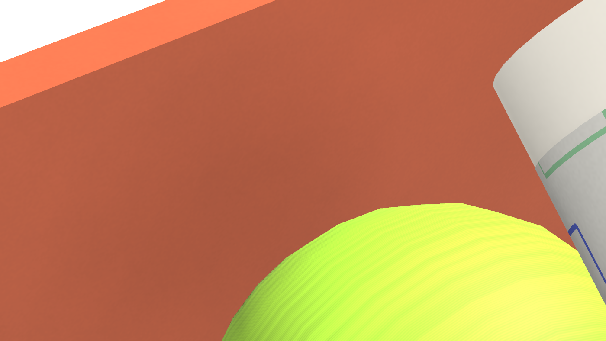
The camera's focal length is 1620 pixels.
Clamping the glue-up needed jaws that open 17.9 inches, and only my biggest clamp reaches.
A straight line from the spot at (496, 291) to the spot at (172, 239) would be 3.3 inches long.
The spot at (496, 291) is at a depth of 9.9 inches.
